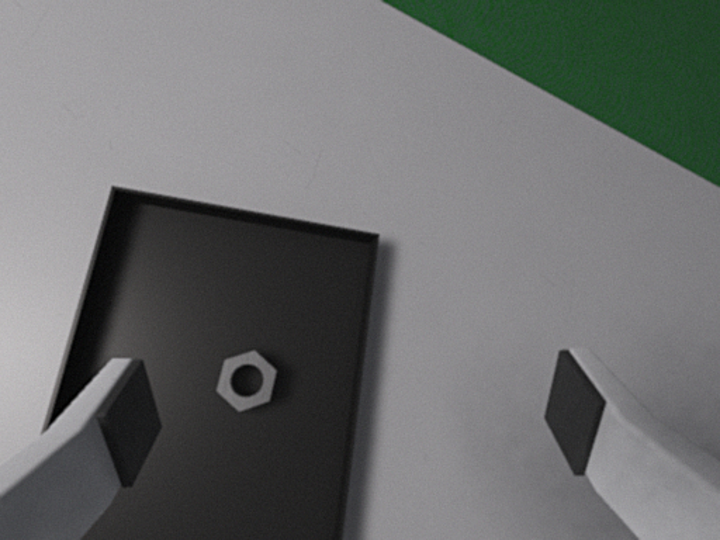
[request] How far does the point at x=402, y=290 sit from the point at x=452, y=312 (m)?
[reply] About 0.048 m
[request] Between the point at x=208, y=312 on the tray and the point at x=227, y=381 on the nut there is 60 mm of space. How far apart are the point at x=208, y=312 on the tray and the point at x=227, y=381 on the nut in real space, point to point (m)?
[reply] 0.06 m
